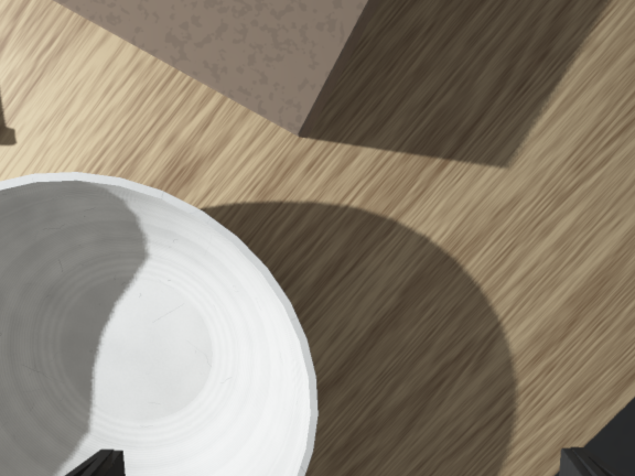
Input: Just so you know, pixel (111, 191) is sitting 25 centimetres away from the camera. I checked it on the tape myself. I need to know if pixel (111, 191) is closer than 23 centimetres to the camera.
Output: no
